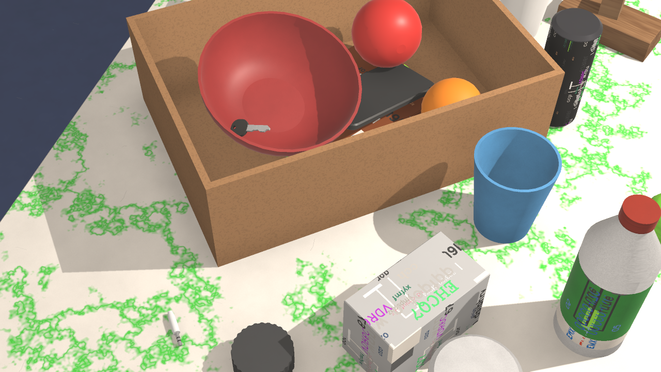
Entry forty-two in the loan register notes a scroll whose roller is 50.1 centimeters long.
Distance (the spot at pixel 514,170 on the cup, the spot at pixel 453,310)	19.7 centimeters.
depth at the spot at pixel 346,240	88.9 centimeters.
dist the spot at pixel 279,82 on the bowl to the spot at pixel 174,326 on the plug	28.9 centimeters.
